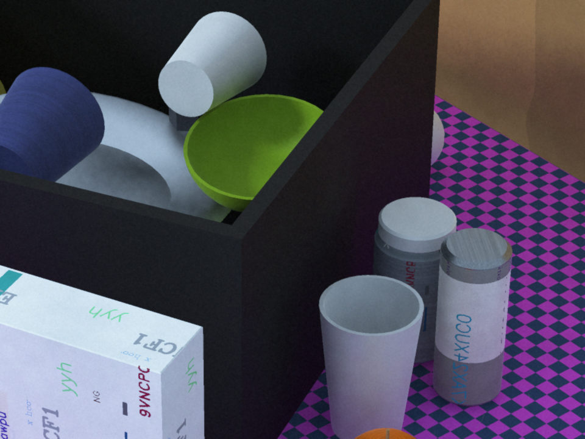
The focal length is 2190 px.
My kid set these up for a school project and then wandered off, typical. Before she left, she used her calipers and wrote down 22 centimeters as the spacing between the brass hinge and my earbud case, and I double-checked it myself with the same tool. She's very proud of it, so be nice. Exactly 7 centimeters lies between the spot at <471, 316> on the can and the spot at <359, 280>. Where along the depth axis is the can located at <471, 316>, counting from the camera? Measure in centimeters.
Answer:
129 centimeters from the camera.
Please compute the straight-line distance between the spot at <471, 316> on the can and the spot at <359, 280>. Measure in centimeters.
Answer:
You said it's 7 centimeters.
